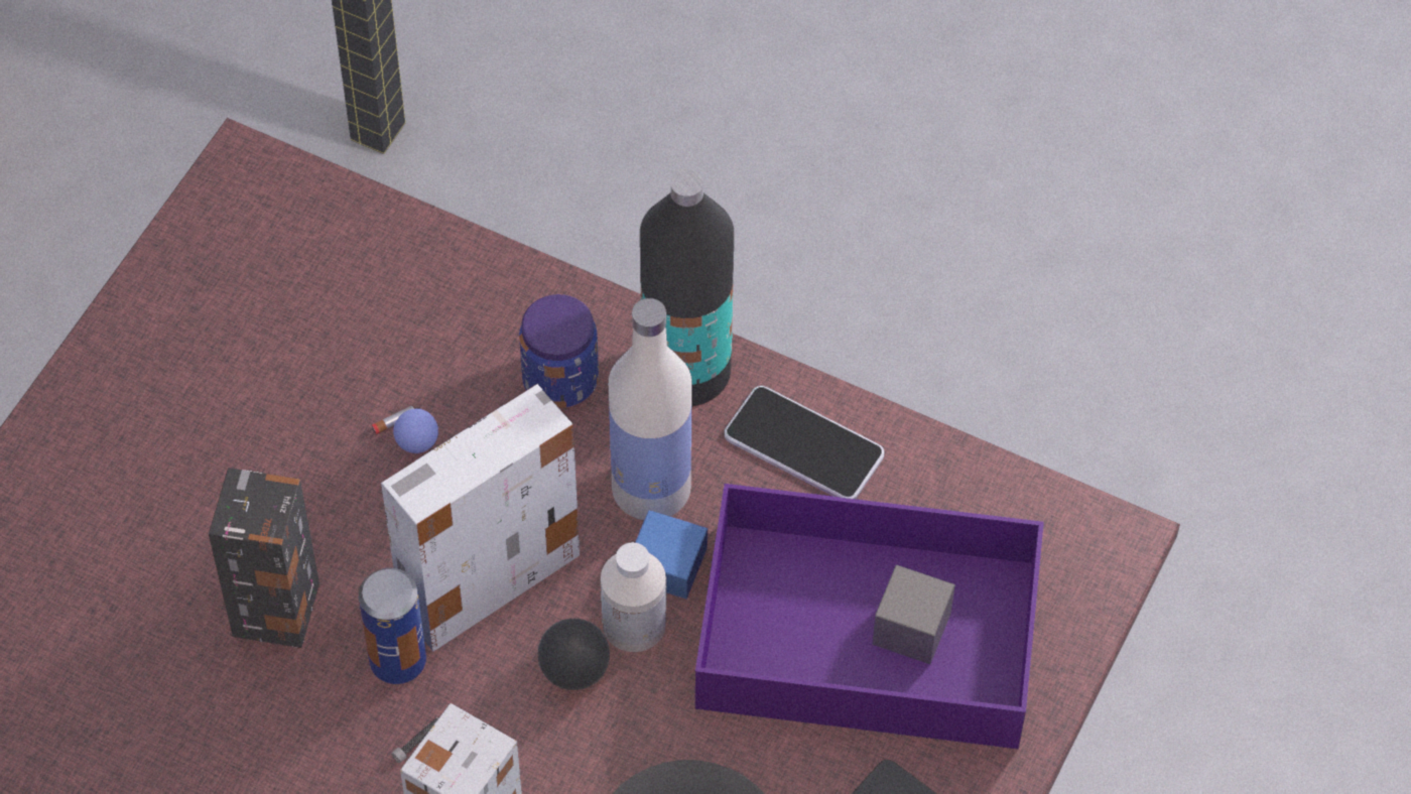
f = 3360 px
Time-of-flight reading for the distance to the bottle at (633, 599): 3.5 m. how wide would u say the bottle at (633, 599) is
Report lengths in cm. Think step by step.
Distance = 350.0 cm (given)
Endpoints: (602, 597), (665, 597)
Span in pixels = 665 − 602 = 63 px
Real span = distance × span in pixels ÷ focal length = 350.0 × 63 ÷ 3360 = 6.6 cm
